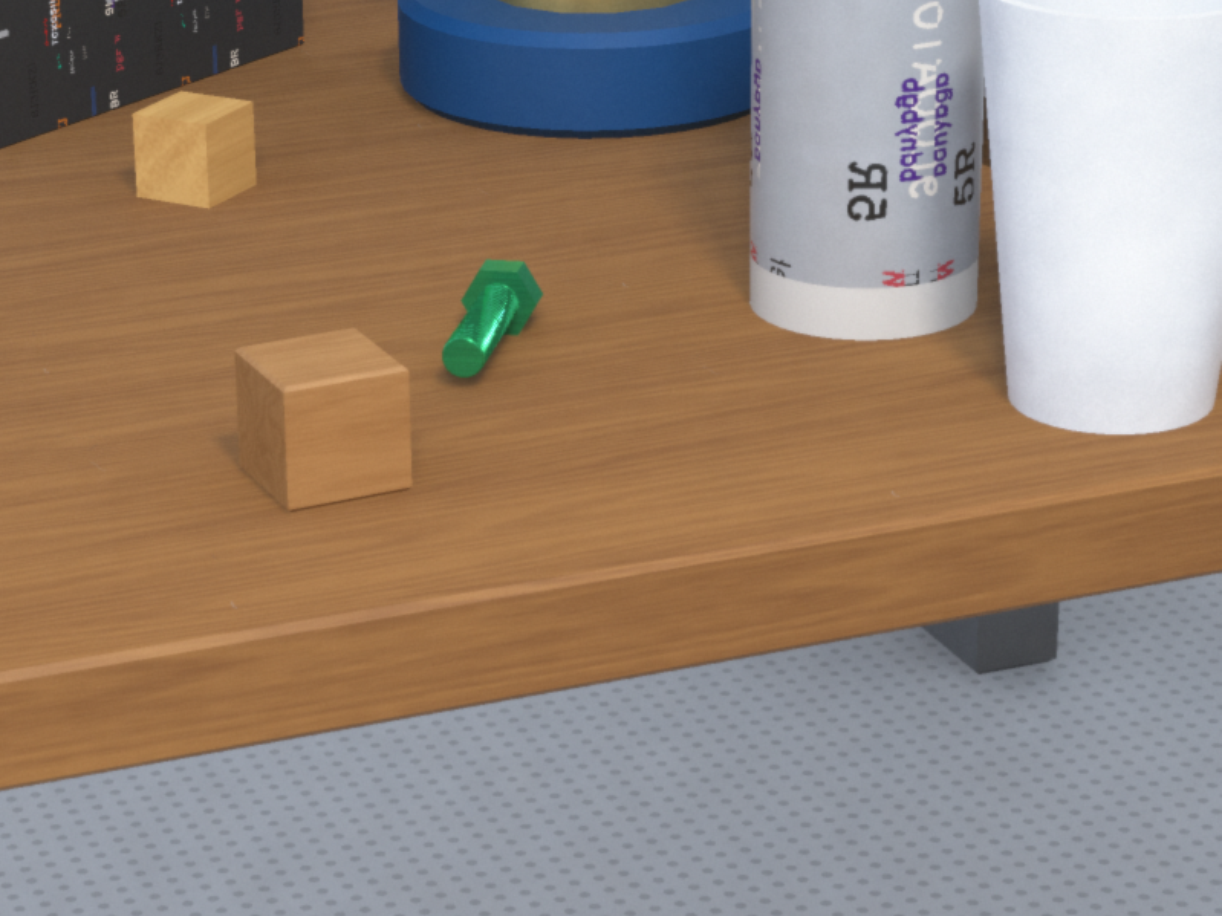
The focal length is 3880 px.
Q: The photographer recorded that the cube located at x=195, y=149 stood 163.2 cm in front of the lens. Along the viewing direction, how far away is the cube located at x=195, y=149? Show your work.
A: Distance from the camera ~ 163.2 cm (given)
So the depth is 163.2 cm.
